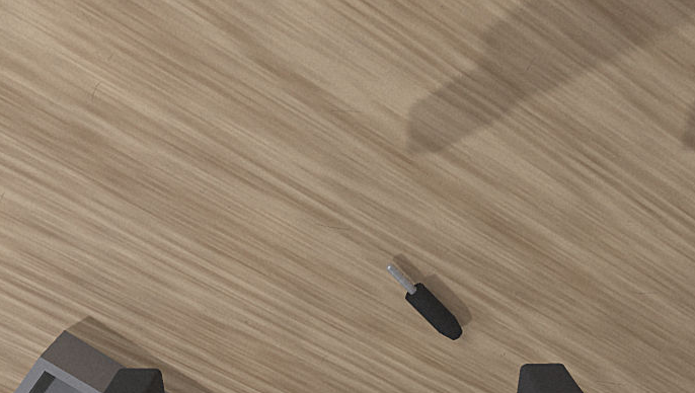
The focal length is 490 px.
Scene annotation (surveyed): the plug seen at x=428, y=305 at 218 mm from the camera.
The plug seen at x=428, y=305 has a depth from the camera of 218 mm.
